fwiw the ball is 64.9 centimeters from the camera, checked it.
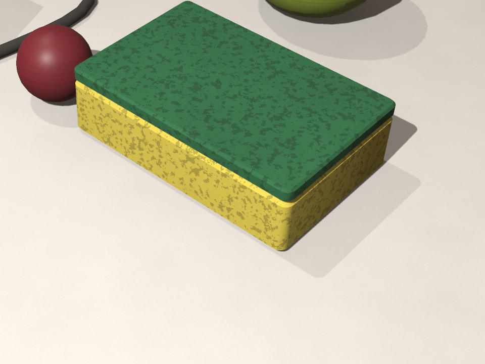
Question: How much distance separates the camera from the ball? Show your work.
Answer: Distance ≈ 64.9 cm, as given
No estimate is needed, so the answer is 64.9 cm.
